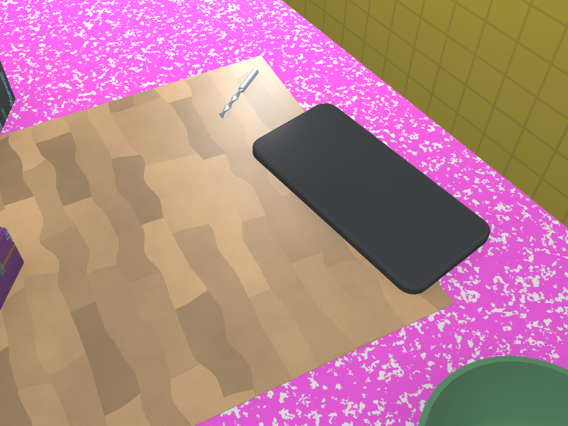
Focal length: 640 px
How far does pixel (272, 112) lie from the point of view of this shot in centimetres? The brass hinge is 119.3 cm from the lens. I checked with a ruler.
Depth: 47.7 cm.
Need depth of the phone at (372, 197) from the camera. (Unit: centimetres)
About 41.7 cm from the camera.
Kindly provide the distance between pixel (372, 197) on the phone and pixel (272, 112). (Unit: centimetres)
Roughly 11 cm in a straight line.
